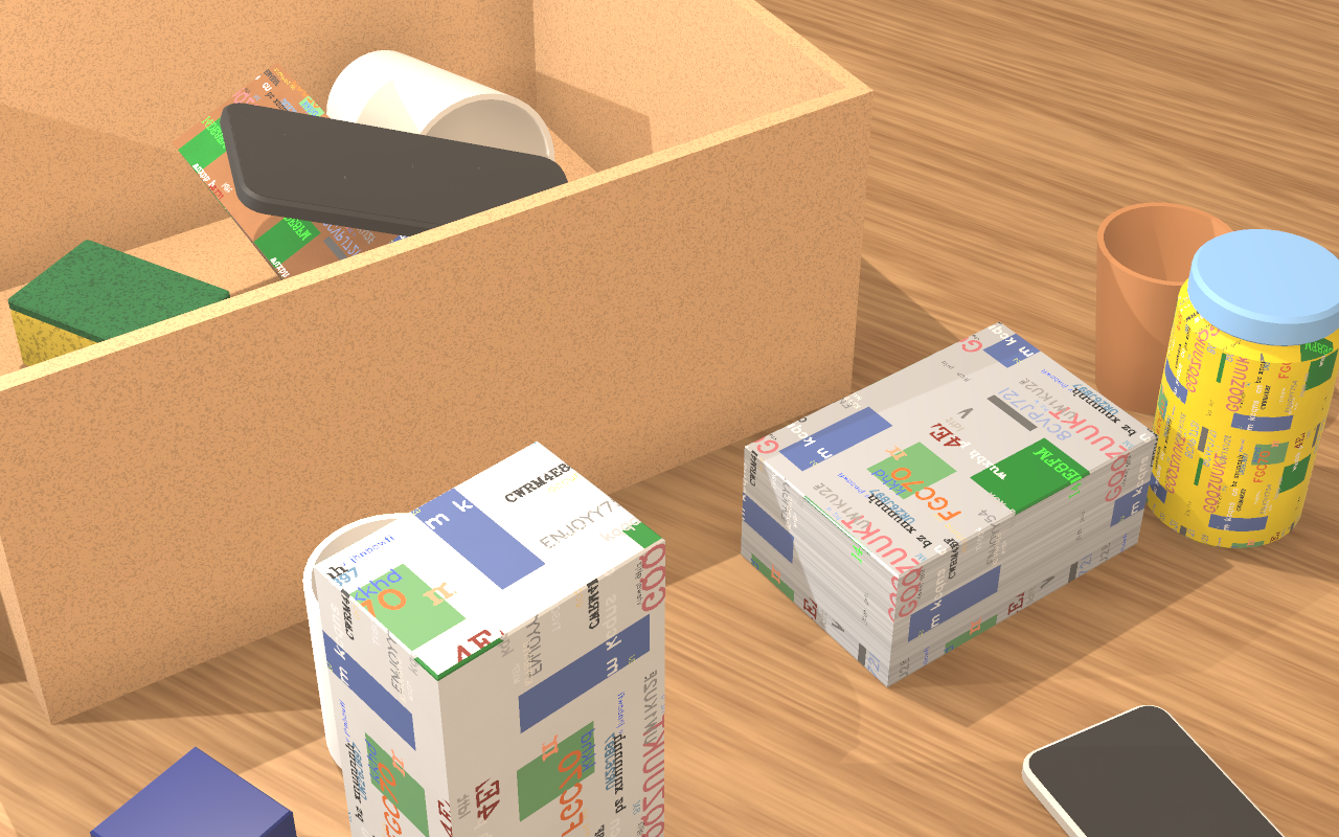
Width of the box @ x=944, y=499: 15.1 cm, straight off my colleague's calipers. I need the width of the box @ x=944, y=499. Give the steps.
Actual span = 15.1 cm (your figure)
Answer: 15.1 cm
